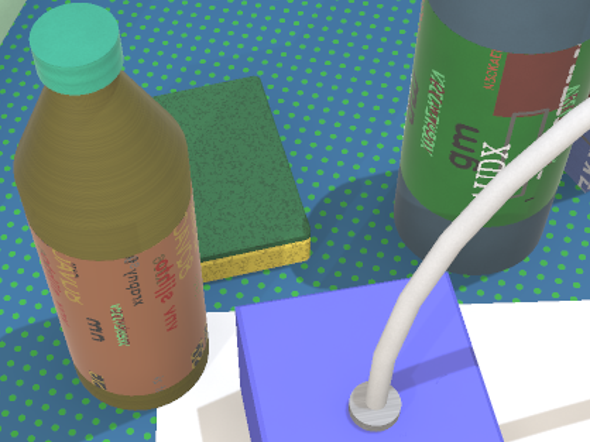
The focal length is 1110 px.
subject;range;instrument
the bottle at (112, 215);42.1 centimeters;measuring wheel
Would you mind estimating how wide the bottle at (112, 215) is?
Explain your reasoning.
Depth = 42.1 cm (from the question)
Edges: (31, 230), (191, 181)
Size in pixels = √((191 - 31)² + (230 - 181)²) = 167 px
Actual size = depth · size in pixels / focal length = 42.1 · 167 / 1110 = 6.3 cm
